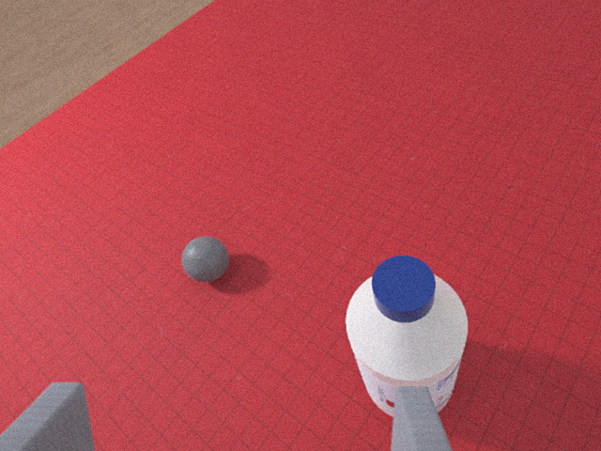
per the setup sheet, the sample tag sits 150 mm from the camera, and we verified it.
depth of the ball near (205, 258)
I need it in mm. 360 mm
